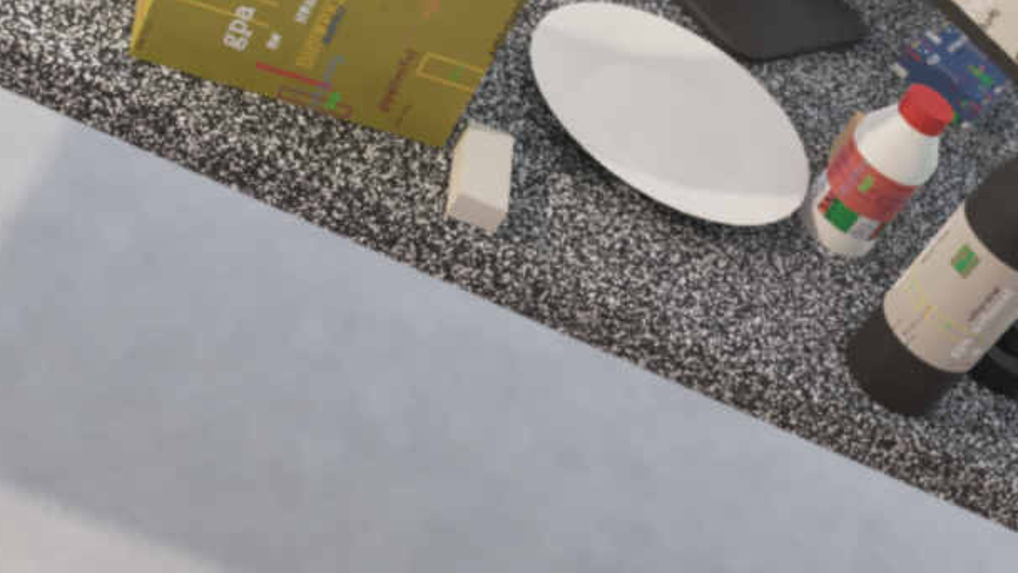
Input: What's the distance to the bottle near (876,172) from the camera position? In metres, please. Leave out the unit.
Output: 0.946
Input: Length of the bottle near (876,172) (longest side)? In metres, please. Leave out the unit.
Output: 0.112
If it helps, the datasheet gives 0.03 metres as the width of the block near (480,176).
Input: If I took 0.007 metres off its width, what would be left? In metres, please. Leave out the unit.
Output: 0.023
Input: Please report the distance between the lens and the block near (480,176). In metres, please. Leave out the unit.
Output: 0.831
